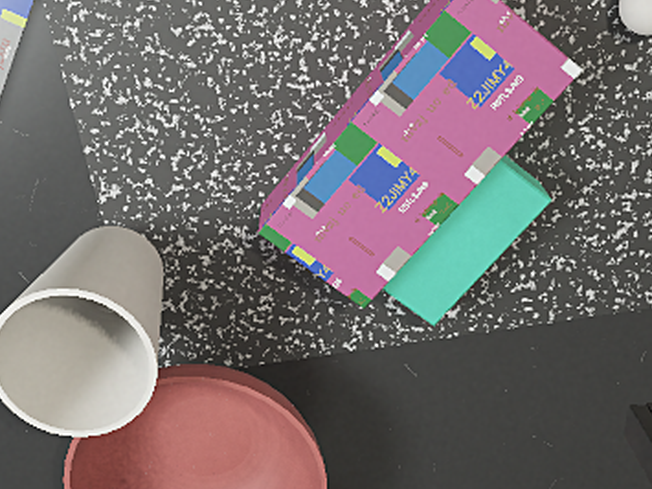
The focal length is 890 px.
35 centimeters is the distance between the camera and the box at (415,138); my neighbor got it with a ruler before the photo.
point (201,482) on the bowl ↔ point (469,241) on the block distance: 18.9 centimeters
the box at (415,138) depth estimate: 35 centimeters
